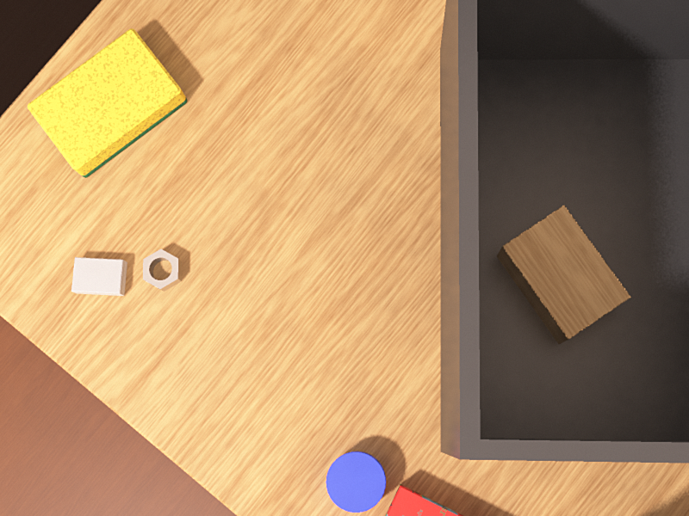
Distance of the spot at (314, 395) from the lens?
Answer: 75.6cm, roughly.
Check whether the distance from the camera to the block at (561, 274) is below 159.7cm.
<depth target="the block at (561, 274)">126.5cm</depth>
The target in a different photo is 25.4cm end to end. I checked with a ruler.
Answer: Yes.
